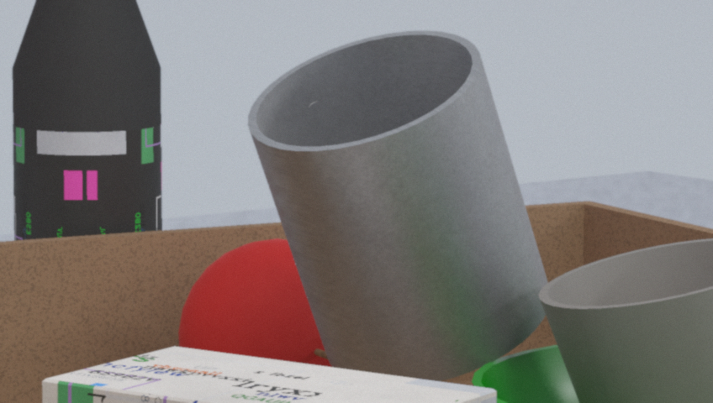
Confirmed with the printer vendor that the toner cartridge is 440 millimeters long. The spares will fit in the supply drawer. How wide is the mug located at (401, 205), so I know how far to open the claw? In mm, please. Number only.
81
